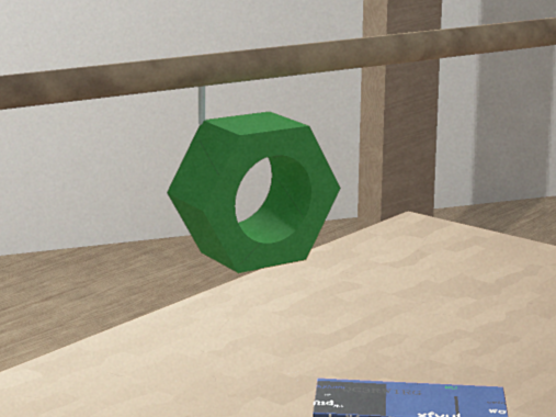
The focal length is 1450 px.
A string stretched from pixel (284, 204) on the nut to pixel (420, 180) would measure 109.5 inches.
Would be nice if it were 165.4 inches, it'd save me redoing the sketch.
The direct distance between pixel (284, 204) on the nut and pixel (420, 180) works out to 109.5 inches.
